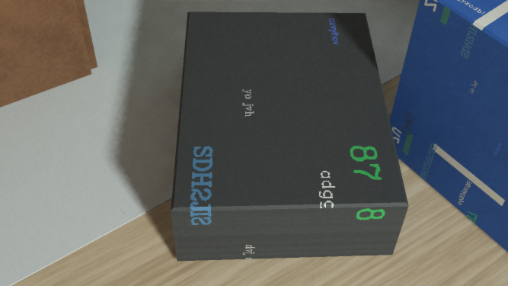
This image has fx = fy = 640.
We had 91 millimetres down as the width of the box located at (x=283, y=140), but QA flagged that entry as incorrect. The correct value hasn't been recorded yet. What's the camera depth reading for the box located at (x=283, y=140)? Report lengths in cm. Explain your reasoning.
True size ≈ 6.9 cm
Edge pixels: (177, 136), (392, 136)
Apparent size = 392 − 177 = 215 px
Depth = focal length × true size ÷ apparent size = 640 × 6.9 ÷ 215 = 20.5 cm
